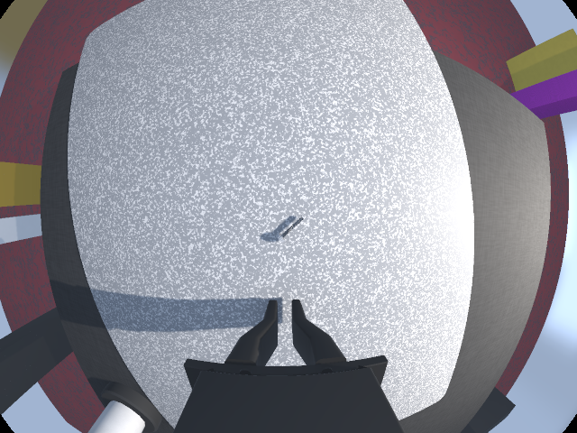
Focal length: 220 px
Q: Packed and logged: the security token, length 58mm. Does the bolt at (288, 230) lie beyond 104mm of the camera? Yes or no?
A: Yes
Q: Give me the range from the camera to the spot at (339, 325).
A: It's 161mm away.
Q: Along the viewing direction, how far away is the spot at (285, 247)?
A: The depth is 153mm.
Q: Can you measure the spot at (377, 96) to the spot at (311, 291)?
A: 163mm or so.
